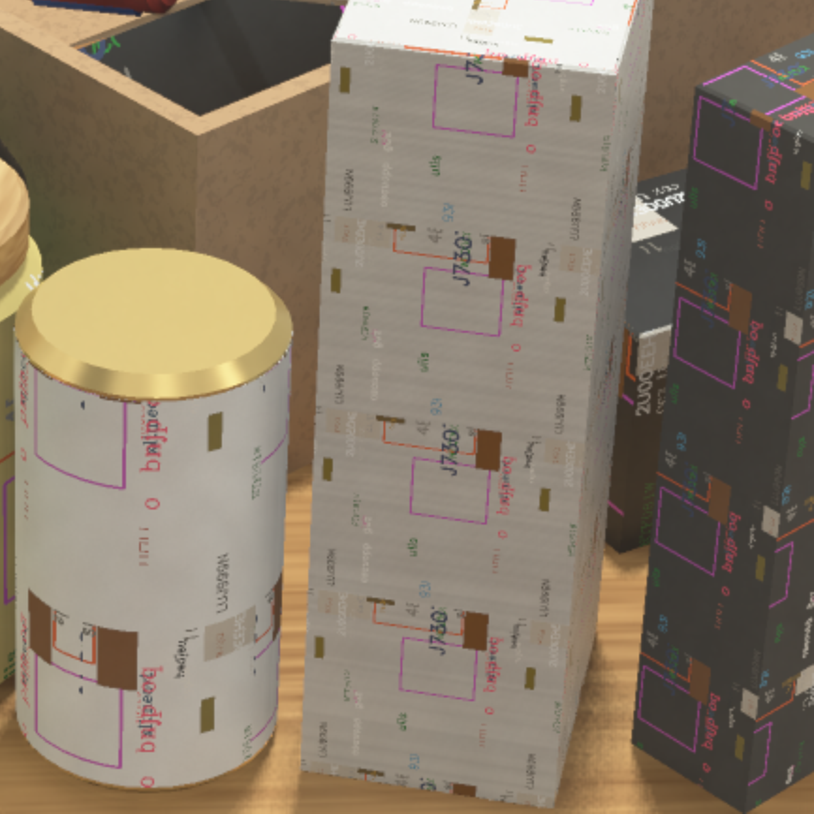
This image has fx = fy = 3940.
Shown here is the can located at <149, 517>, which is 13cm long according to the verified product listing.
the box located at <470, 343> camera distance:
88.3cm.
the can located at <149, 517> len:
13cm.
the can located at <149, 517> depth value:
90.1cm.
